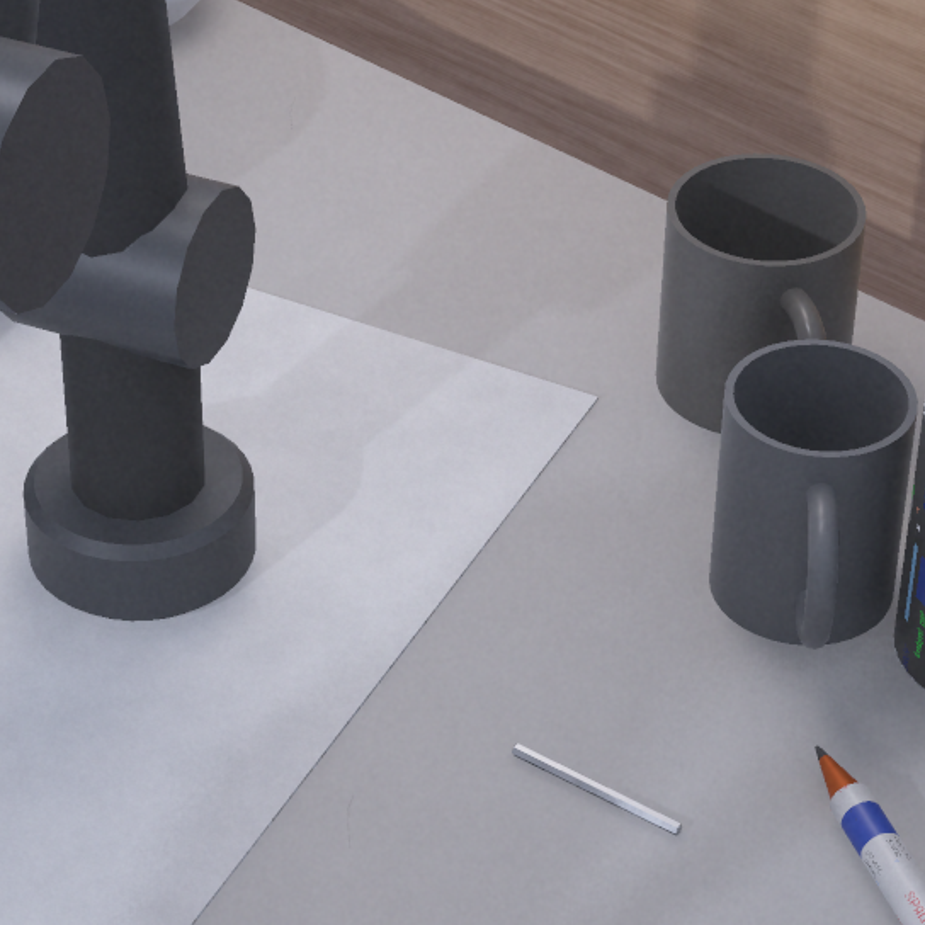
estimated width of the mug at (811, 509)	2.5 inches
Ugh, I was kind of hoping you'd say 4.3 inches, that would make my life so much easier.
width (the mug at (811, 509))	2.5 inches
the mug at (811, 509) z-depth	42.3 inches
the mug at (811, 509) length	4.2 inches
